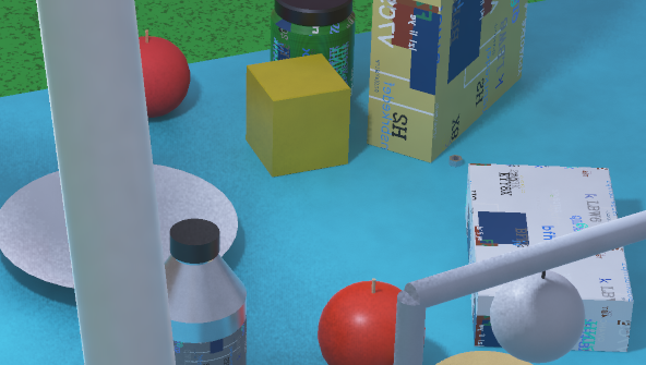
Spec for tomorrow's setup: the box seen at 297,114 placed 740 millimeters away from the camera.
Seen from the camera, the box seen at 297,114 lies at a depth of 1559 millimeters.
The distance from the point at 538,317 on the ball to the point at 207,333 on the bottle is 363 millimeters.
